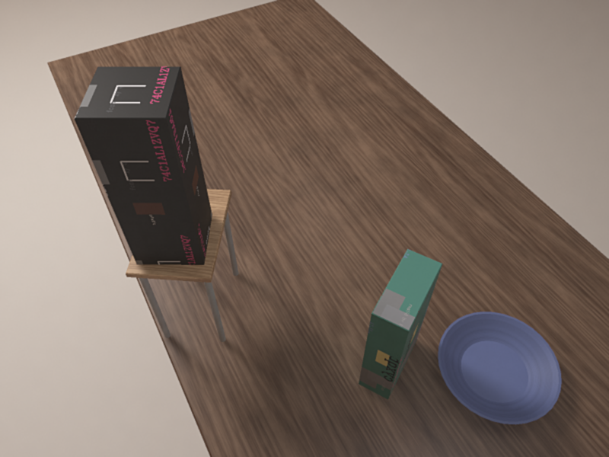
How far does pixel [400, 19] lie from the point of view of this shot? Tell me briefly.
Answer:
Maybe 241.4 cm.
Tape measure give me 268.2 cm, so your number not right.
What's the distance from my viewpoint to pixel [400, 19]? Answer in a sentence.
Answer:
That's given as 268.2 cm.
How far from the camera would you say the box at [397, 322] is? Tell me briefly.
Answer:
56.8 cm from the camera.
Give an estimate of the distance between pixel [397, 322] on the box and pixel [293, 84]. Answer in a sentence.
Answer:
I get 74.1 cm.
